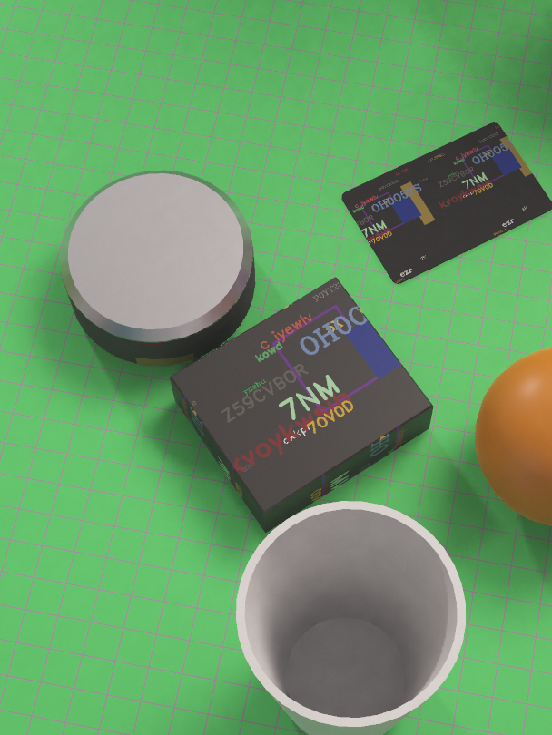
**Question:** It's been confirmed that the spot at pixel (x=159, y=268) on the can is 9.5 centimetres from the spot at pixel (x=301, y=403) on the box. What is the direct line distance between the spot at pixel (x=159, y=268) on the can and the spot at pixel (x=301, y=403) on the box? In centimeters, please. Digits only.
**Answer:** 9.5

